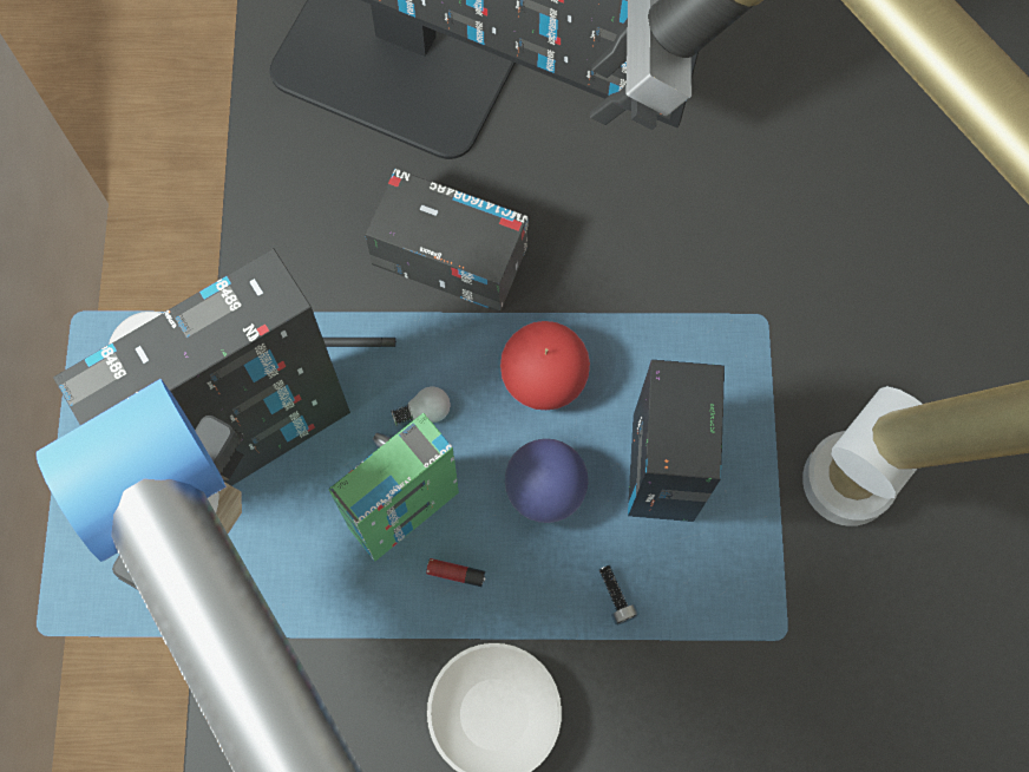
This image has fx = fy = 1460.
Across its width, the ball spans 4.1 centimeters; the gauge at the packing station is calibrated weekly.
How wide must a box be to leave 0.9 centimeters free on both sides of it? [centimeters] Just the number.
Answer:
5.9
